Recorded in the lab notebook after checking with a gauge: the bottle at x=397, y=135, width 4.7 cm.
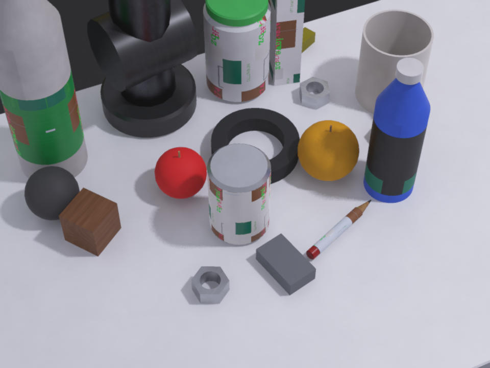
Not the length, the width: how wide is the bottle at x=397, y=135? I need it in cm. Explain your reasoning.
Actual span = 4.7 cm (your figure)
Answer: 4.7 cm
